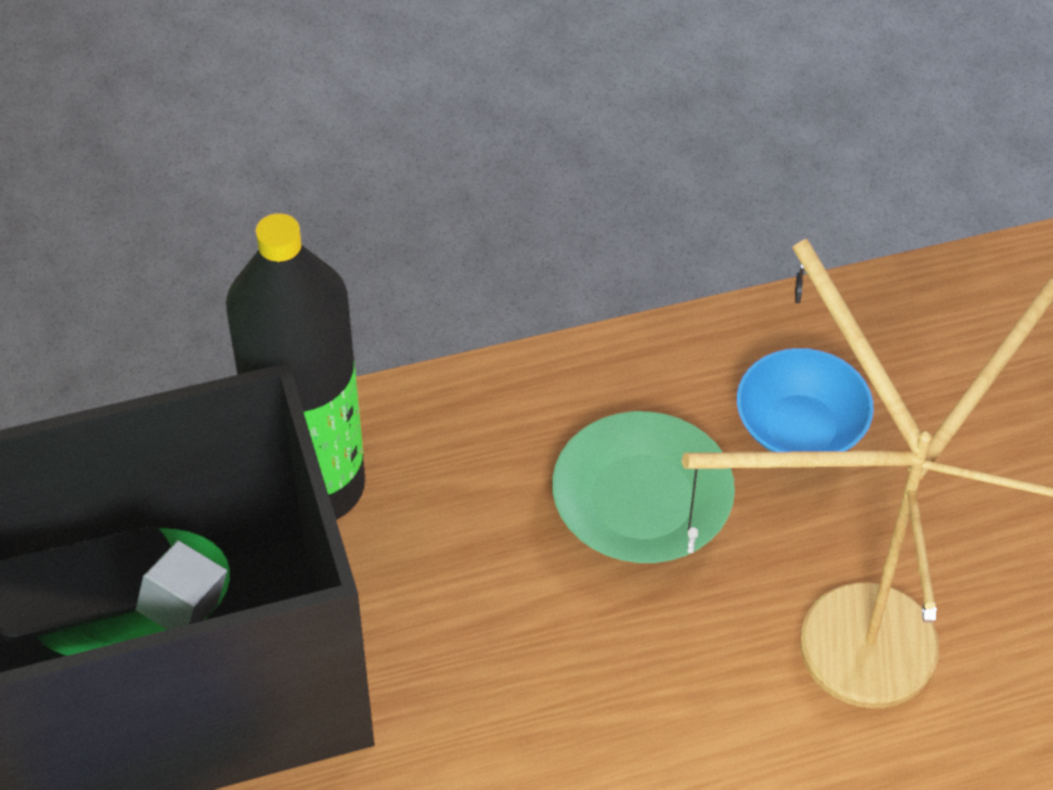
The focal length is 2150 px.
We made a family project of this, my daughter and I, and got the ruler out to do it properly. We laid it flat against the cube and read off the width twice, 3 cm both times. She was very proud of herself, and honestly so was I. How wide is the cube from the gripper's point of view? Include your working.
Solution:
Physical size: about 3.0 cm (given)
There's nothing to calculate: the width is 3.0 cm.
